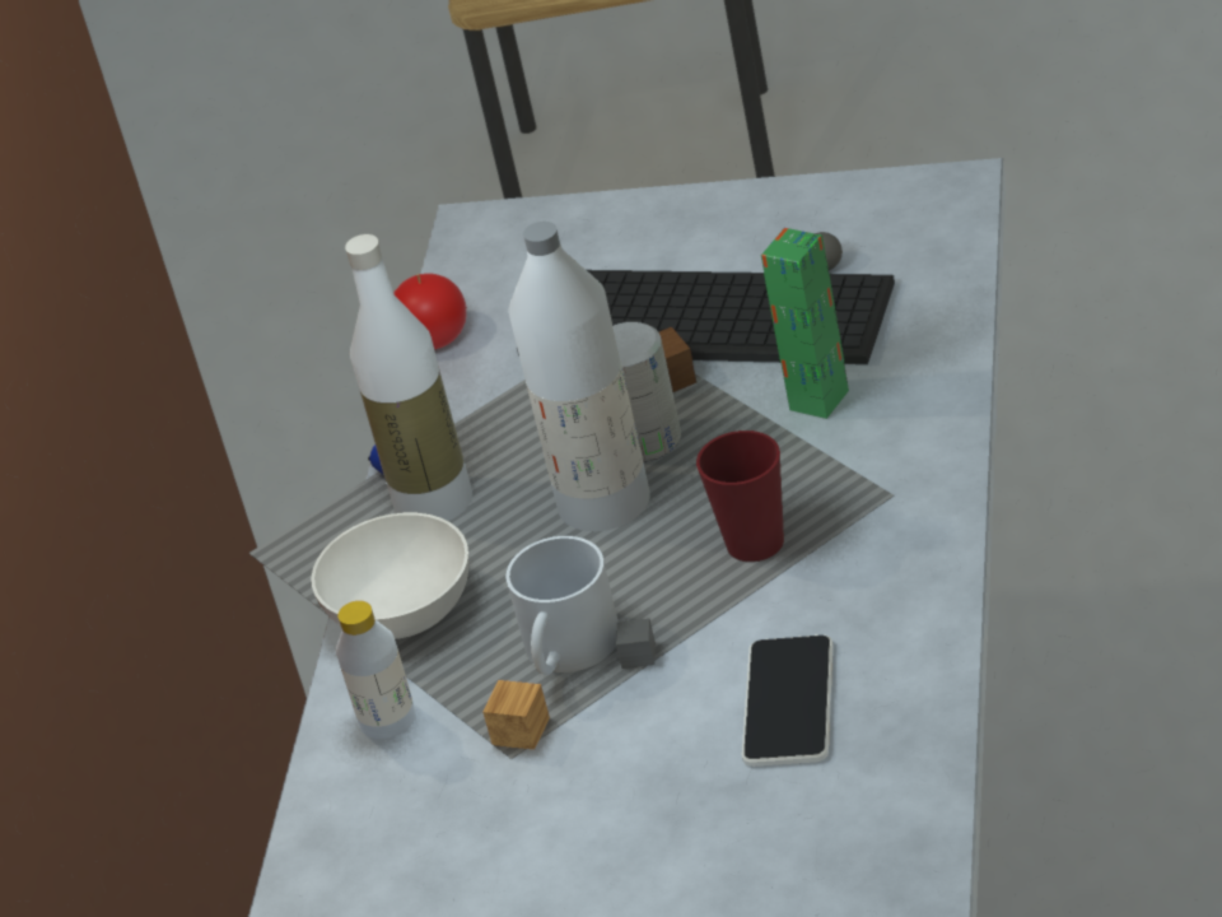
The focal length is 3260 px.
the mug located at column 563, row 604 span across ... 0.09m
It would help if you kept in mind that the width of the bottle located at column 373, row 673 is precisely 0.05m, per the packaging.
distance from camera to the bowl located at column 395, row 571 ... 2.99m
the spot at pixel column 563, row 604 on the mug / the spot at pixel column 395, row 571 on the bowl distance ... 0.24m
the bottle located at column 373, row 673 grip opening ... 0.05m
